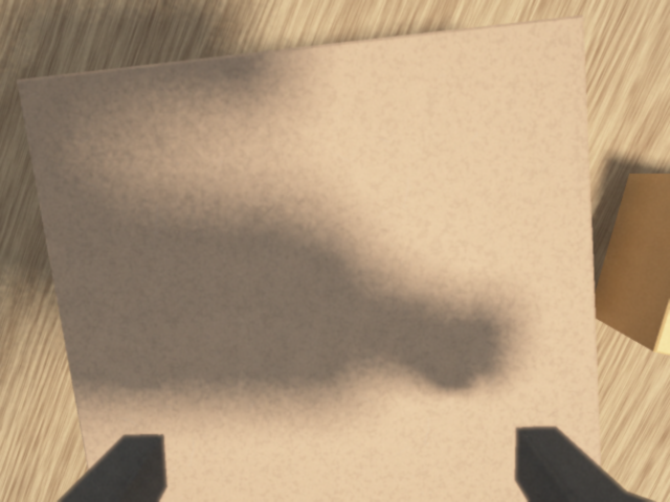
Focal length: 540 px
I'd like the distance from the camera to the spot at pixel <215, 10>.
202 millimeters
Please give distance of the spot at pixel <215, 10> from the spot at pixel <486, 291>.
145 millimeters
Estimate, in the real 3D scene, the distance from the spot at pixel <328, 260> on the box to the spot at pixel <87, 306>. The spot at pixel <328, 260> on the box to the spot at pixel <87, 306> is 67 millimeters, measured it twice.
67 millimeters
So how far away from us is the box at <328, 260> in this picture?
144 millimeters
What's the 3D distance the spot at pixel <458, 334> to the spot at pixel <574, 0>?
142 millimeters
